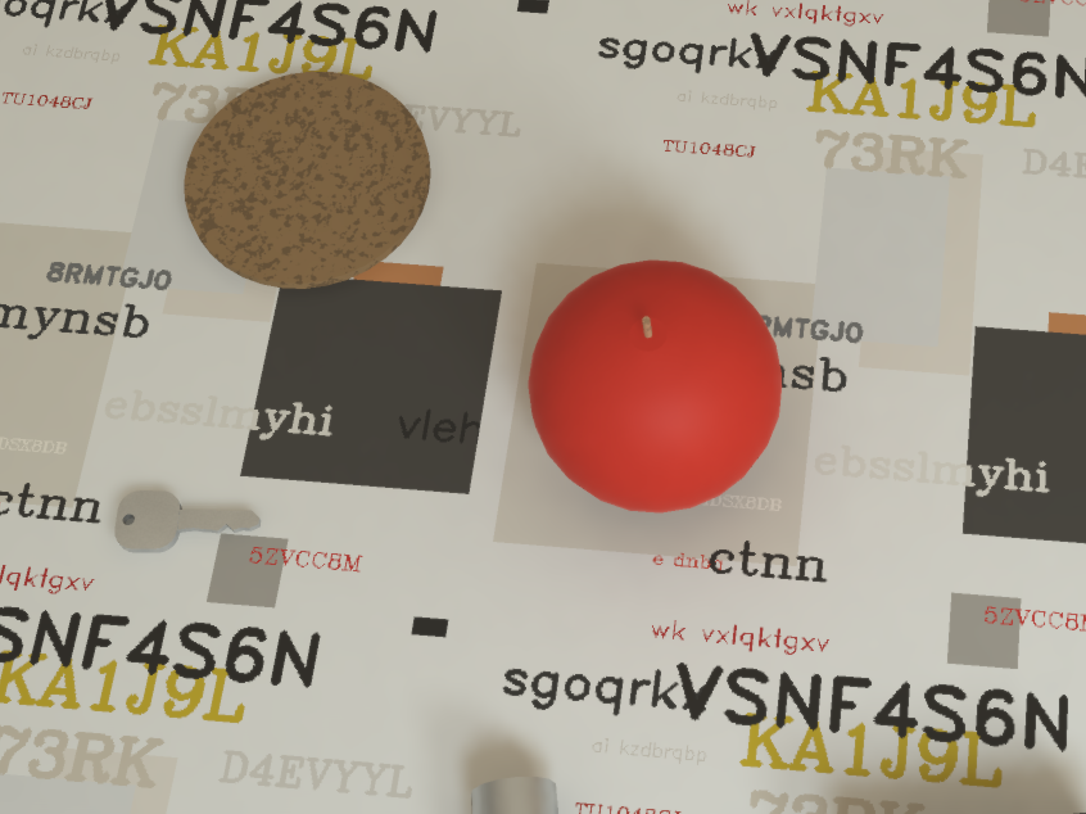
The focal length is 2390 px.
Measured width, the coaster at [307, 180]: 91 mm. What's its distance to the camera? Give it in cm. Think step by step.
True size: about 9.1 cm (given)
Edge pixels: (189, 213), (425, 146)
Size in the image = sqrt((425 - 189)^2 + (213 - 146)^2) = 245 px
Distance from the camera = focal length * true size / size in the image = 2390 * 9.1 / 245 = 88.8 cm
